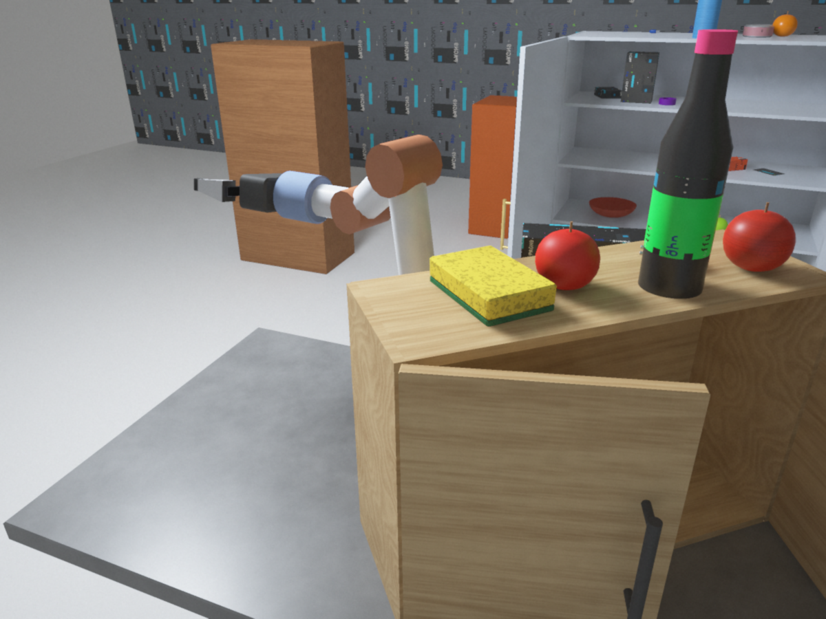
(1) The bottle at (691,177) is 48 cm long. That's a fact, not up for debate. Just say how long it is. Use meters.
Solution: 0.48
